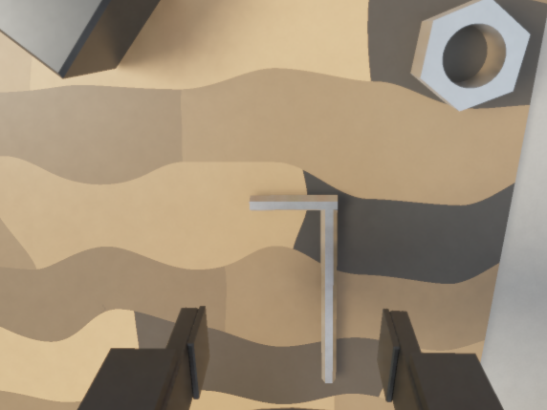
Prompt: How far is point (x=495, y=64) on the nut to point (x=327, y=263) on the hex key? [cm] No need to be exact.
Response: About 8 centimetres.

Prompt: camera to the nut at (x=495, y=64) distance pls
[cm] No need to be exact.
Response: About 11 centimetres.

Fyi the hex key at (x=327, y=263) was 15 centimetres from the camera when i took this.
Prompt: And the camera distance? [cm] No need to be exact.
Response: 15 centimetres.

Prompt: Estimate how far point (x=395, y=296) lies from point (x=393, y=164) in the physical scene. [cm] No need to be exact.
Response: About 5 centimetres.

